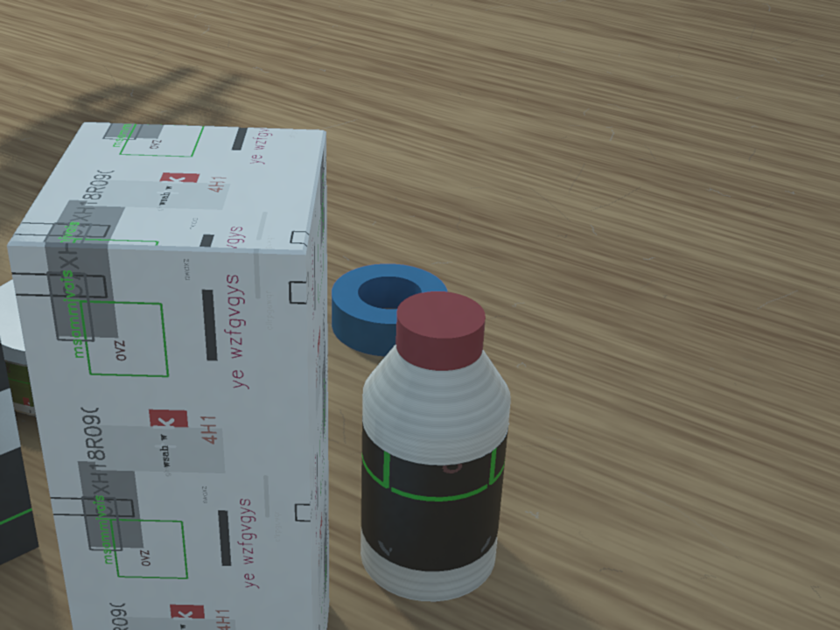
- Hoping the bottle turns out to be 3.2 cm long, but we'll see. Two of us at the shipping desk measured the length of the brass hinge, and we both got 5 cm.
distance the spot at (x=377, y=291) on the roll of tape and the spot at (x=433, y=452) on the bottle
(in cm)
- 21.3 cm
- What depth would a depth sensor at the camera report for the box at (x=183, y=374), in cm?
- 28.3 cm
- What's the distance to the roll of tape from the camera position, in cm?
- 59.3 cm
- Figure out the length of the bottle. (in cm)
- 11.6 cm
